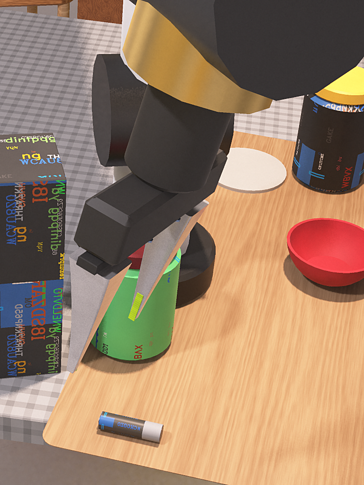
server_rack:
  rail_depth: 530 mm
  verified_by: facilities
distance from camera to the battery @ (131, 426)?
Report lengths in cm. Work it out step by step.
Actual size ≈ 1.4 cm
Edges: (128, 435), (132, 418)
Size in the image = √((132 − 128)² + (435 − 418)²) = 17 px
Focal length ≈ 1050 px
Distance from the camera = focal length × actual size / size in the image = 1050 × 1.4 / 17 = 86.5 cm
